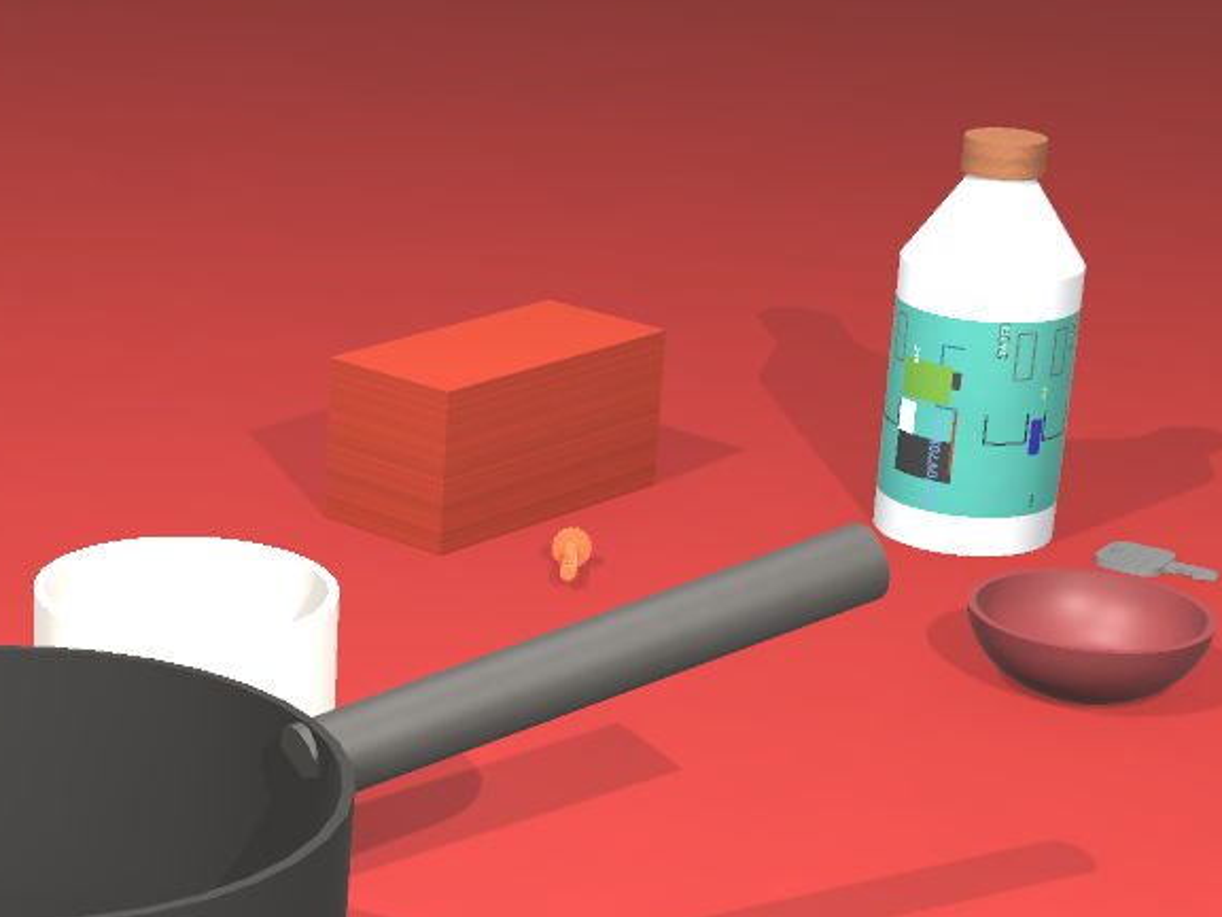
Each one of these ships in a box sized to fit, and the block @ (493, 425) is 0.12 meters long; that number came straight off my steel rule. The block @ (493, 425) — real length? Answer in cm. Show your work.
Physical span = 12.0 cm (as stated)
There's nothing to calculate: the length is 12.0 cm.
